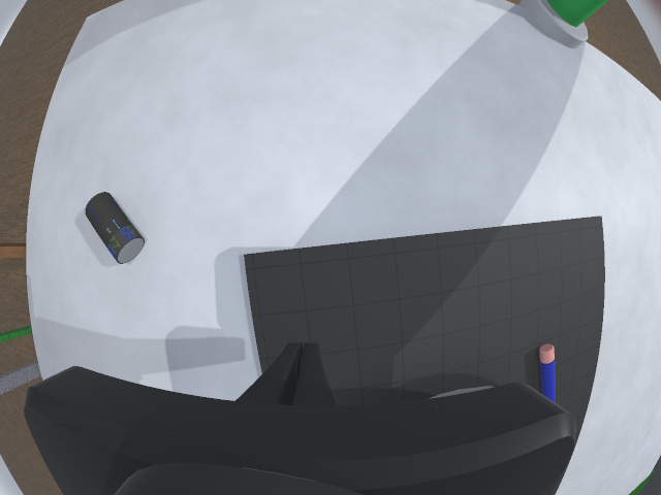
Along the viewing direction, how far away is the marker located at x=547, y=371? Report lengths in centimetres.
16.7 cm.
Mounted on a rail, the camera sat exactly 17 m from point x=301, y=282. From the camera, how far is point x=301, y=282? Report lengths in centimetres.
I think there's been a mix-up: it looks like 17.4 cm, not 17 m.
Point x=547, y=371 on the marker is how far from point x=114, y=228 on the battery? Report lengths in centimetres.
34.3 cm.
